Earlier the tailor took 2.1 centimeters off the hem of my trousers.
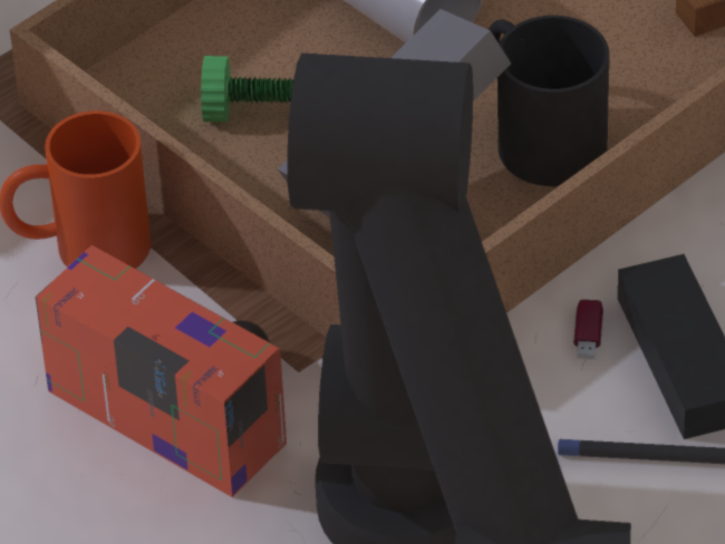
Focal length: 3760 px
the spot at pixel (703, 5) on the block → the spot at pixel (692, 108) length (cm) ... 15
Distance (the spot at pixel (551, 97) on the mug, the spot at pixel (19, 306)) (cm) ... 40
